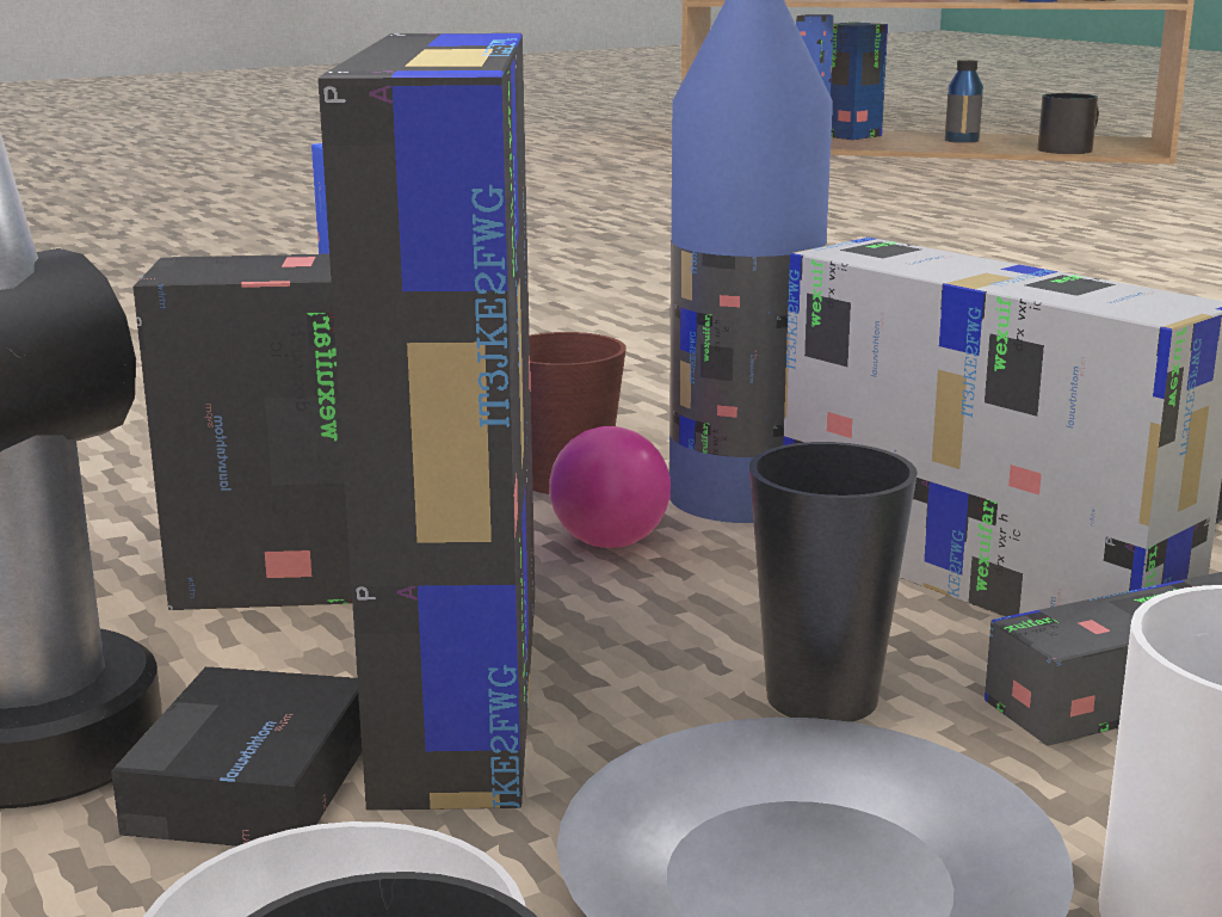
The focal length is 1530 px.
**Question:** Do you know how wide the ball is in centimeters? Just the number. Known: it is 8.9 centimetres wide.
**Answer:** 8.9

